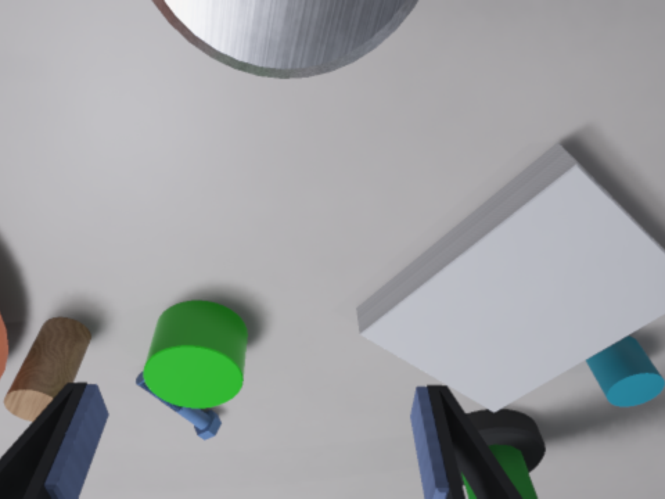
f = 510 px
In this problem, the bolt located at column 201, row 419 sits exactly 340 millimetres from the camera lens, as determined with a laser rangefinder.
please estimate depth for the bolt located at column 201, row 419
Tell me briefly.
Depth: 340 millimetres.
